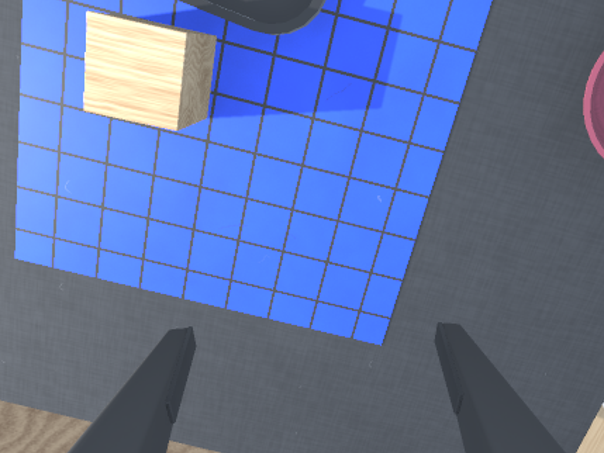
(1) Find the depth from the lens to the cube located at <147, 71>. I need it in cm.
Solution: That's 22.7cm.
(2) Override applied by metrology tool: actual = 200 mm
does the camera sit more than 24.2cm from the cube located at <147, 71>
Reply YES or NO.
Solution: NO
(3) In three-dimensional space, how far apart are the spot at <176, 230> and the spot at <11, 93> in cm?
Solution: I get 10.6cm.
